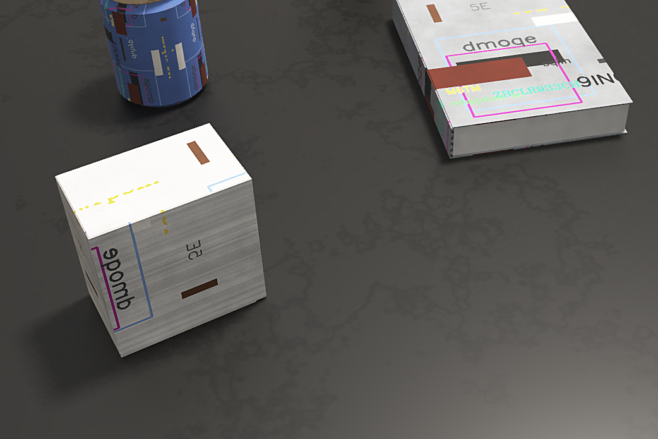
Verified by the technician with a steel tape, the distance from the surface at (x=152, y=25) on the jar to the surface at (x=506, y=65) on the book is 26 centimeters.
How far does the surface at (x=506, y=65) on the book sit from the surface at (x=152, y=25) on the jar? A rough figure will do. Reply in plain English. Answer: From the surface at (x=152, y=25) on the jar to the surface at (x=506, y=65) on the book it is 26 centimeters.
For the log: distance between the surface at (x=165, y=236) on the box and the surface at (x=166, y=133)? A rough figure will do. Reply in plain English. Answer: Going straight from the surface at (x=165, y=236) on the box to the surface at (x=166, y=133) covers 21 centimeters.
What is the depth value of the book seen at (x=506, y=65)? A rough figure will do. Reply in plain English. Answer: The camera is separated from the book seen at (x=506, y=65) by 75 centimeters.
